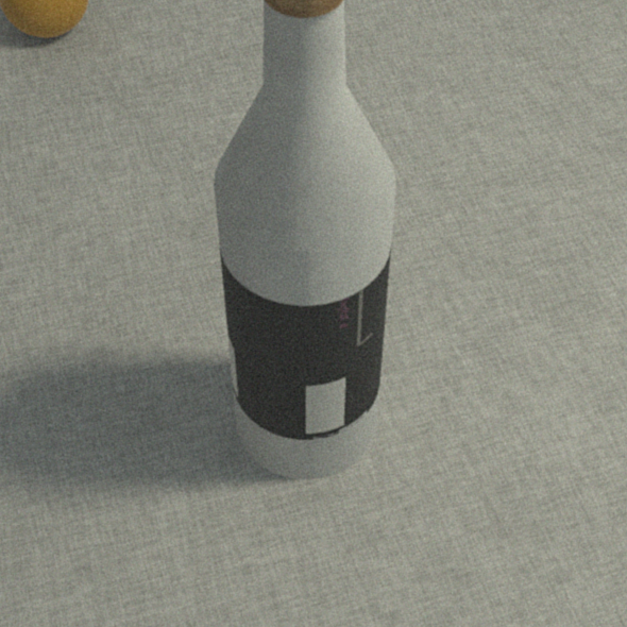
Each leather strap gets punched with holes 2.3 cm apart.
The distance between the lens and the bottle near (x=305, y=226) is 48.8 cm.
